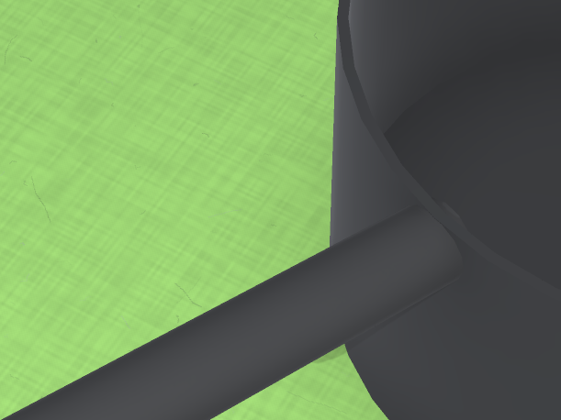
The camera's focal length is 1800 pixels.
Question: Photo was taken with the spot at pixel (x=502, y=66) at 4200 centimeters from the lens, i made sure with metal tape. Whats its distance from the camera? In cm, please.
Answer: About 61.2 centimeters, going by the photo. Is 4200 centimeters a typo?

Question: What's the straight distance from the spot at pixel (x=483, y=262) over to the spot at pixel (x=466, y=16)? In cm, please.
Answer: about 17.4 centimeters

